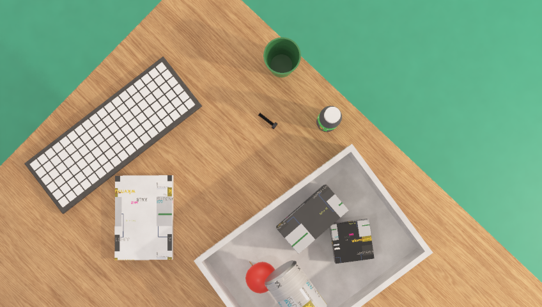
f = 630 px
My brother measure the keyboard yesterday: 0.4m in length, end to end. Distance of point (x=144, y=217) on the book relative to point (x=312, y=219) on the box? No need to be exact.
I get 0.4m.
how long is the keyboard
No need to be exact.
Based on your figure, 0.4m.
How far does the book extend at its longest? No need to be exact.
0.2m.
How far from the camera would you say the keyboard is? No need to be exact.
1.4m from the camera.
